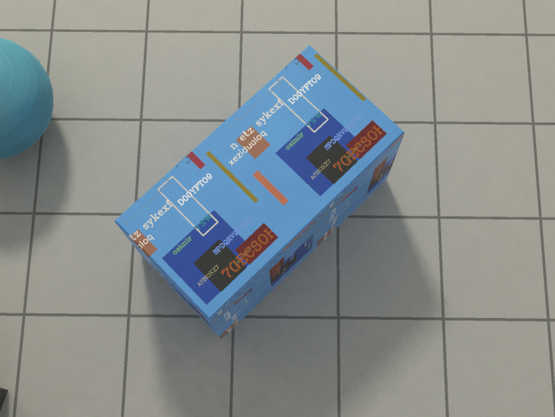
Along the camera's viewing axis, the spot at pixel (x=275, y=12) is 495mm out.
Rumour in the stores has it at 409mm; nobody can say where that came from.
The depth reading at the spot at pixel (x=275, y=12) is 495mm.
